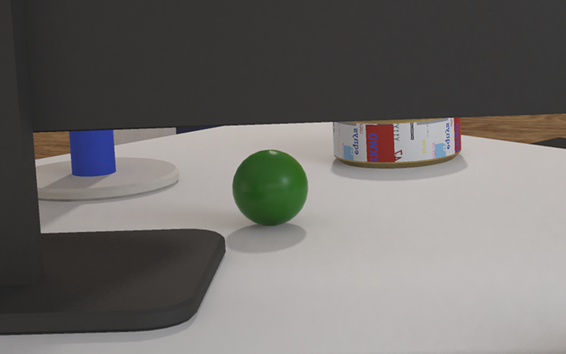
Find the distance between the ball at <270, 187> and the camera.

99 cm

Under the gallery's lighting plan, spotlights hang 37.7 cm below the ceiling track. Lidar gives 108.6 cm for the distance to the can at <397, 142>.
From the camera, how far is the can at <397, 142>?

108.6 cm

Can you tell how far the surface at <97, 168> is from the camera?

107.6 cm

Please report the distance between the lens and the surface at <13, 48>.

79.3 cm

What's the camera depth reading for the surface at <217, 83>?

81.4 cm

